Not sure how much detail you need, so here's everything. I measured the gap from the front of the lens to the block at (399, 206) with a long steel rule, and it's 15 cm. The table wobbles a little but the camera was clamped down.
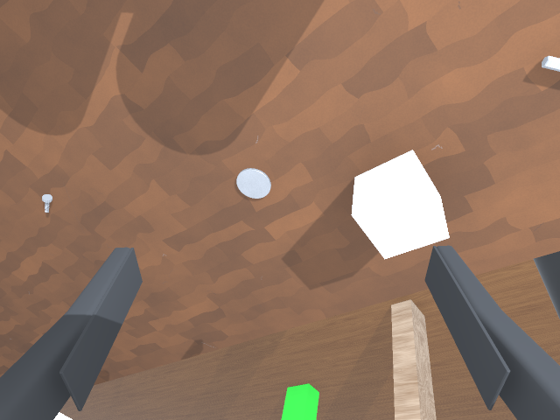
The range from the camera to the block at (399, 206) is 15 cm.
